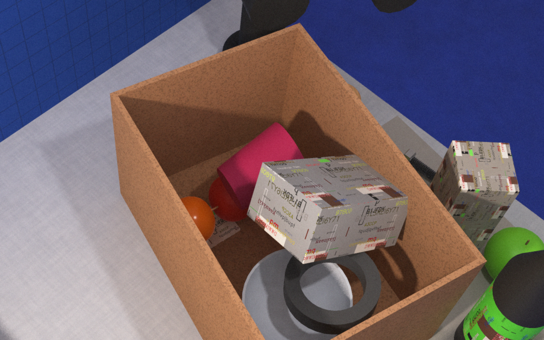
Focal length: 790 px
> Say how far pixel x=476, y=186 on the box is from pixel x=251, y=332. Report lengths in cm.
33.3 cm
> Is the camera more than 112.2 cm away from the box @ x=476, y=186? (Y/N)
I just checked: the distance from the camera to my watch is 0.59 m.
N
